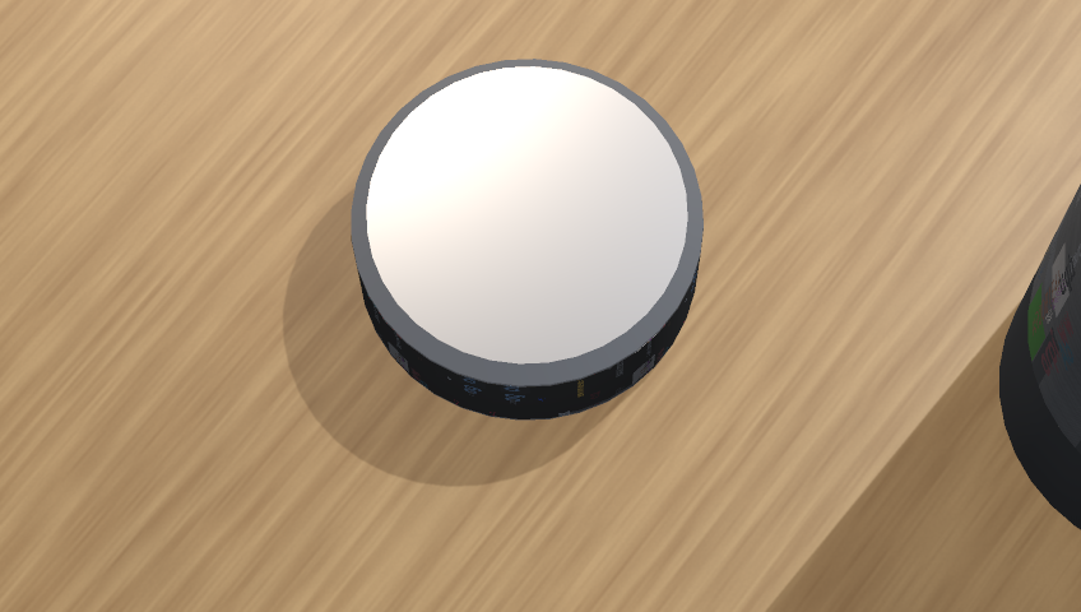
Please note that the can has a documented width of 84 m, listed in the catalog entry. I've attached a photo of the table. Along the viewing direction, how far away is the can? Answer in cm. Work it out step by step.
84 m can't be right, so I'll go by the picture.
True size ≈ 8.4 cm
Endpoints: (353, 249), (702, 229)
Size in pixels = √((702 − 353)² + (249 − 229)²) = 350 px
Focal length ≈ 2460 px
Distance from the camera = focal length × true size / size in pixels = 2460 × 8.4 / 350 = 59.0 cm
